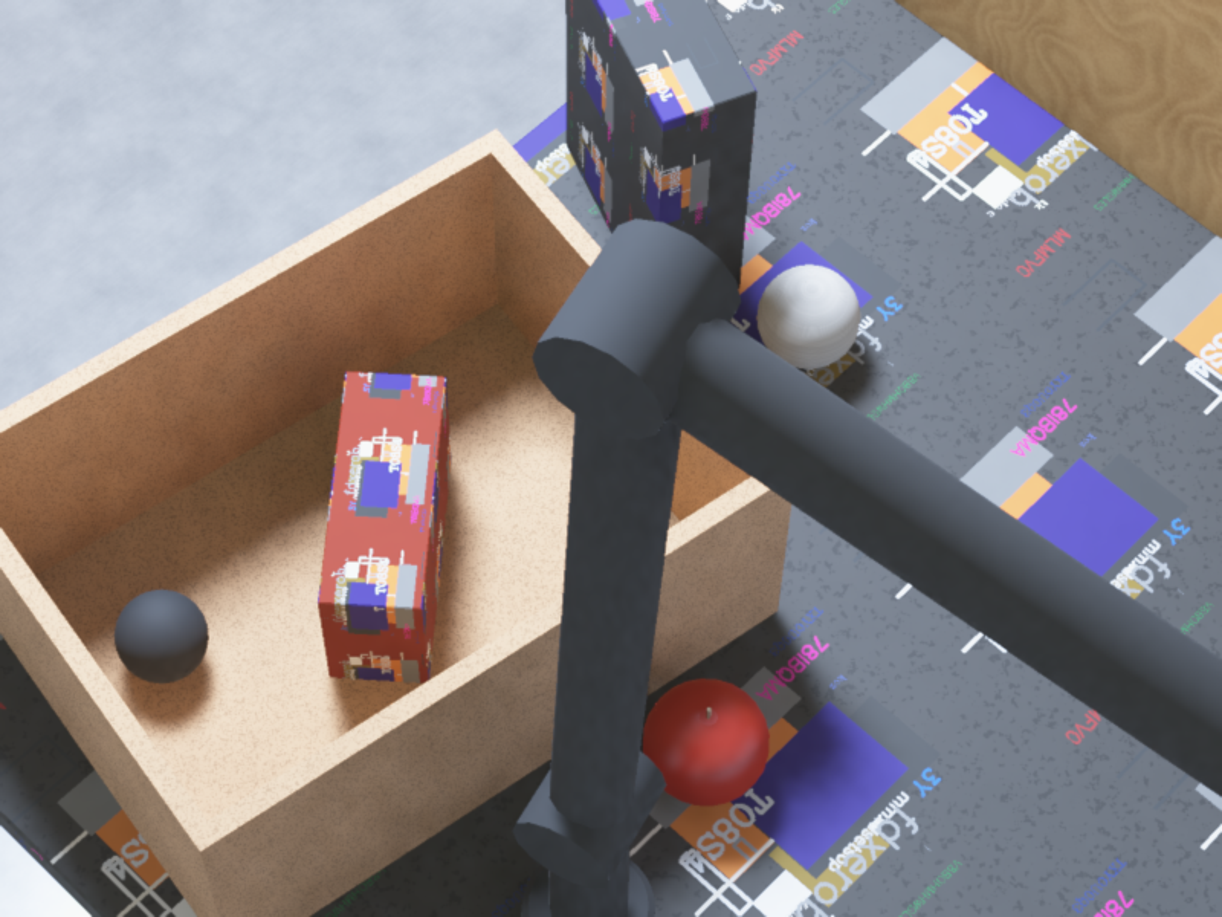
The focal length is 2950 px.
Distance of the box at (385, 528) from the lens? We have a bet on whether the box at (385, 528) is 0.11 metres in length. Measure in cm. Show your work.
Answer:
Real size ≈ 18.7 cm
Edge pixels: (369, 680), (400, 374)
Apparent size = sqrt((400 - 369)^2 + (680 - 374)^2) = 308 px
Distance from the camera = focal length * real size / apparent size = 2950 * 18.7 / 308 = 179.1 cm
